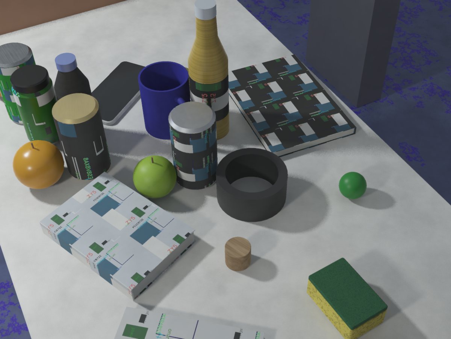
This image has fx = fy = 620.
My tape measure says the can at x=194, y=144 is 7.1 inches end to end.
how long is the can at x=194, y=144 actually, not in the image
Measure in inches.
7.1 inches

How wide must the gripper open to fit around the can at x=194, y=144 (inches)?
3.4 inches

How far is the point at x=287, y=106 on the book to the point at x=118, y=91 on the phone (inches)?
15.9 inches

